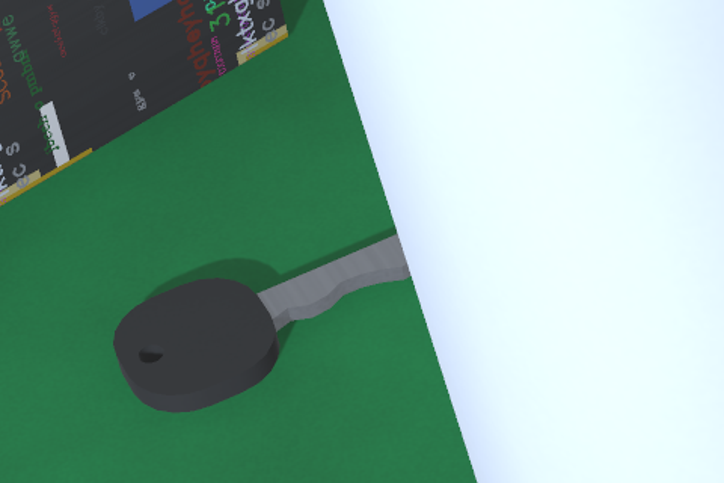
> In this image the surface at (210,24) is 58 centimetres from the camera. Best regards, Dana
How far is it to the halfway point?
29 centimetres
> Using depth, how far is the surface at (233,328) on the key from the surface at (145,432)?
Approximately 2.2 centimetres
